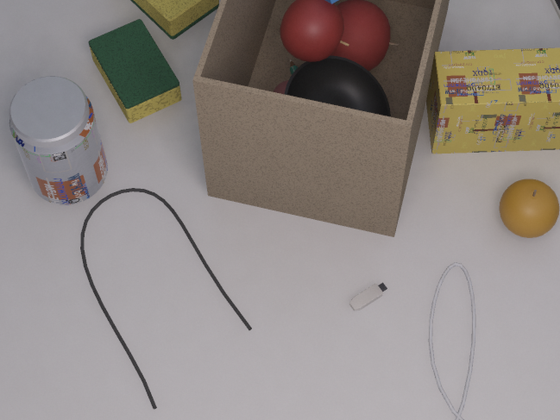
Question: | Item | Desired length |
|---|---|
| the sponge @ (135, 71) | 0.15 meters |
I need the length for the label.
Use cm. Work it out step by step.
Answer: Distance from the camera ≈ 134.6 cm
Edge pixels: (112, 30), (158, 110)
Apparent size = √((158 - 112)² + (110 - 30)²) = 92 px
Focal length ≈ 1240 px
Actual size = distance from the camera × apparent size / focal length = 134.6 × 92 / 1240 = 10.0 cm
